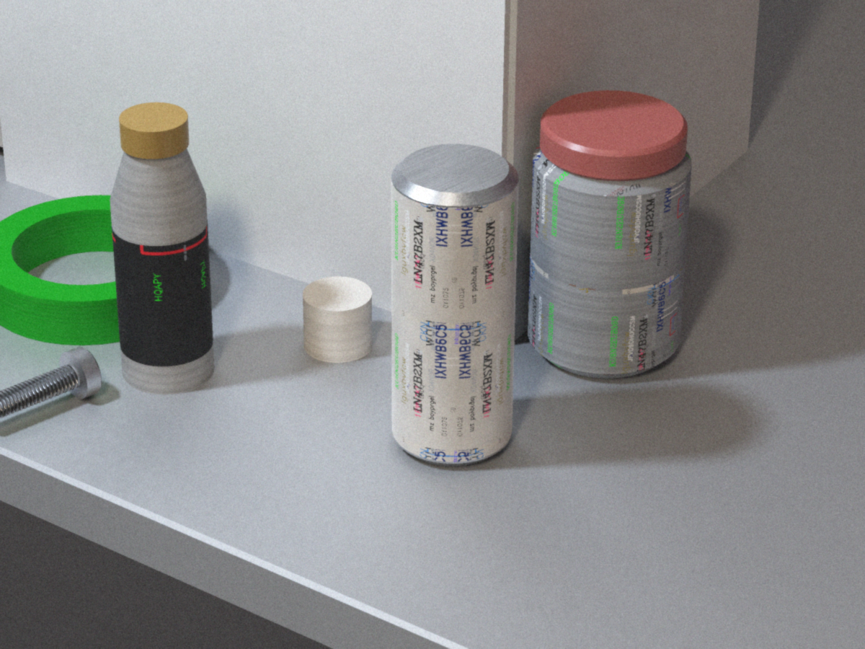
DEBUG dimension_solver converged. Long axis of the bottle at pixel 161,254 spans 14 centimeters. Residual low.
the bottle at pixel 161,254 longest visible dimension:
14 centimeters.
